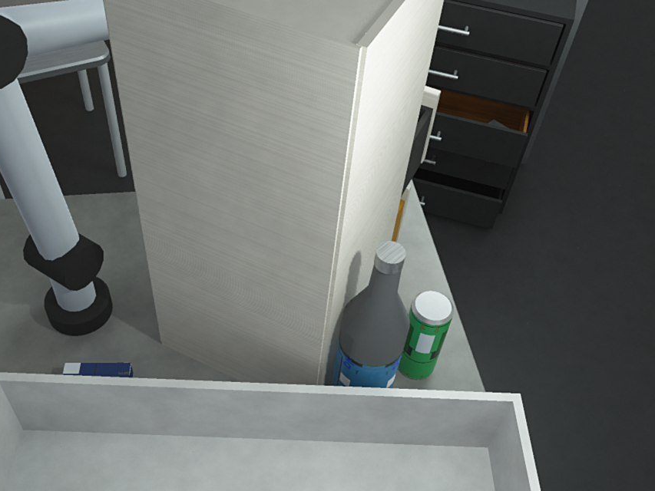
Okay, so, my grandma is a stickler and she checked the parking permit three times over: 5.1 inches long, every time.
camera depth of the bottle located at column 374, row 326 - 29.9 inches
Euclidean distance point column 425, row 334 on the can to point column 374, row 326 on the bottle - 5.7 inches
